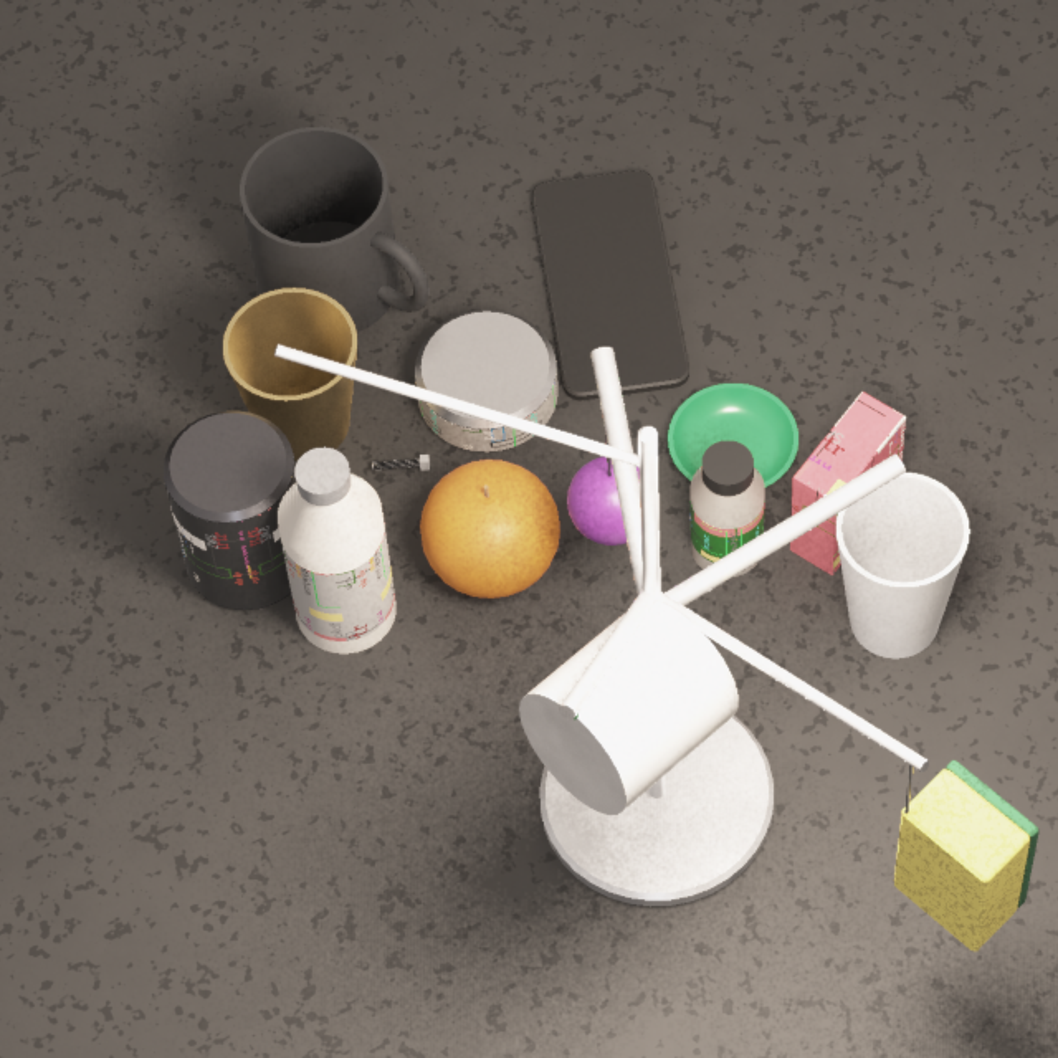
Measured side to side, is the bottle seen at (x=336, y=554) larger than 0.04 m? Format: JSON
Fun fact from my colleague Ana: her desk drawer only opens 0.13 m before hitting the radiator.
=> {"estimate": true}
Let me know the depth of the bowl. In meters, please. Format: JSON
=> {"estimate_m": 2.22}
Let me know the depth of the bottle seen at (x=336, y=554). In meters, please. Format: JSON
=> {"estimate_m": 2.05}
